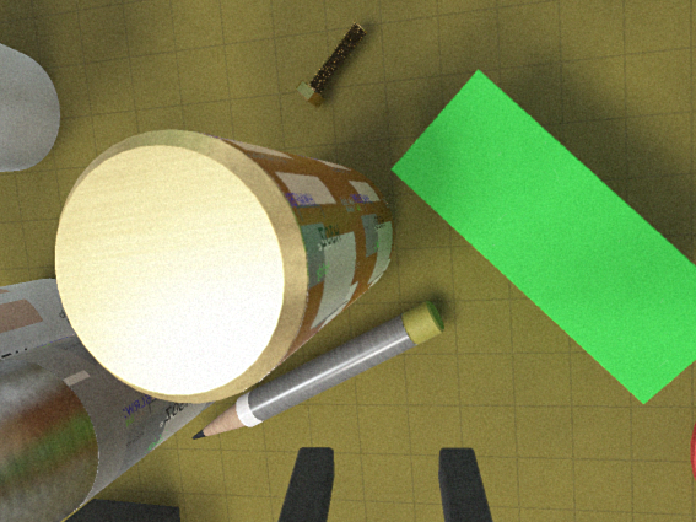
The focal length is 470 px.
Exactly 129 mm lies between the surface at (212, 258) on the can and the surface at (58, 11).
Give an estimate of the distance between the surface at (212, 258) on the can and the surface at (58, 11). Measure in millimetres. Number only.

129

